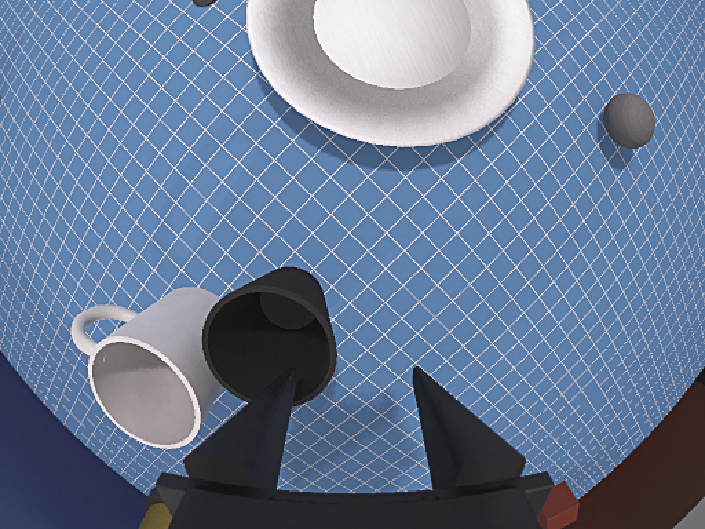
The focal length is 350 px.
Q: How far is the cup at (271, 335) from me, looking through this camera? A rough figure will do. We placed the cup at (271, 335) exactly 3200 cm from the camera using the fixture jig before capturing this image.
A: About 22 cm, going by the photo. Is 3200 cm a typo?
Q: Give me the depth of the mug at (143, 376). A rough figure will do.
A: About 20 cm.
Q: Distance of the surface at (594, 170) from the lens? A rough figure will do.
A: About 21 cm.
